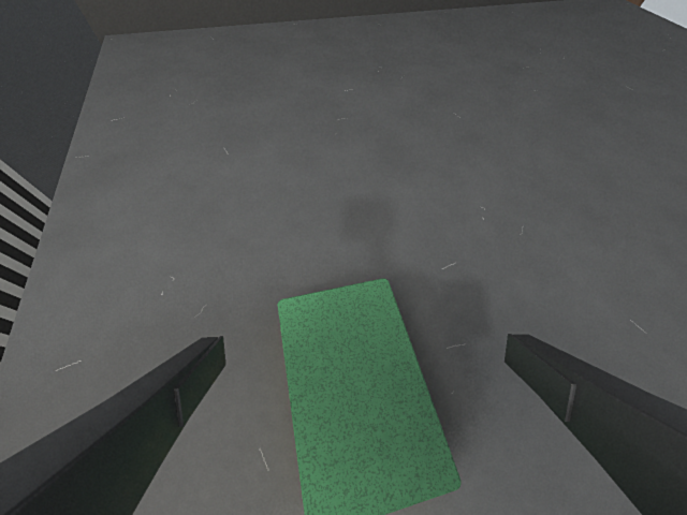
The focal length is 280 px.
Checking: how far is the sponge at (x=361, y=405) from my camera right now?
14.6 cm
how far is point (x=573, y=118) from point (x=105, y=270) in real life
51.9 cm
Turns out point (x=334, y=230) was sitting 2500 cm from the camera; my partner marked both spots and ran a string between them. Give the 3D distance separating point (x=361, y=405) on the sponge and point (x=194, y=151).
28.6 cm
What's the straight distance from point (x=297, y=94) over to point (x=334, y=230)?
21.8 cm
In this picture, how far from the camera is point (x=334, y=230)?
2500 cm can't be right. It looks like about 24 cm.
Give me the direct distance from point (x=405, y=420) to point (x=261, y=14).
59 cm
